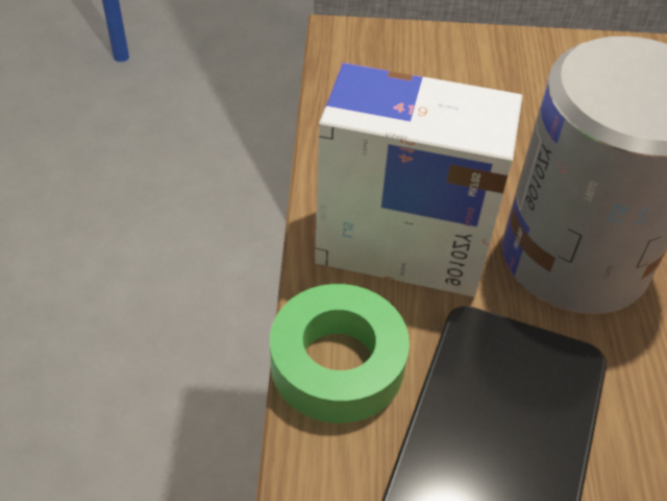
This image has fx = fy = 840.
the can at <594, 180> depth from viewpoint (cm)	33.5
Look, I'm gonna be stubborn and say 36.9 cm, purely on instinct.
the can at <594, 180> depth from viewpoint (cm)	33.5
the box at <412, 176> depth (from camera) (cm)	35.4
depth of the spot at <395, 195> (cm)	36.5
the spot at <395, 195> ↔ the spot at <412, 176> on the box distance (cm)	1.4
